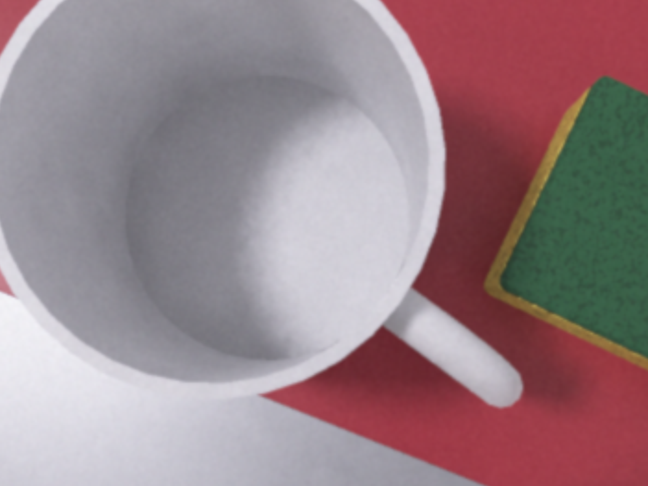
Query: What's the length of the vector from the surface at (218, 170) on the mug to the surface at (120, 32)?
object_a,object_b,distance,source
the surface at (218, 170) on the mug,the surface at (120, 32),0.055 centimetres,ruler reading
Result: It looks closer to 5.6 centimetres, so I'd double-check that 0.055 centimetres.
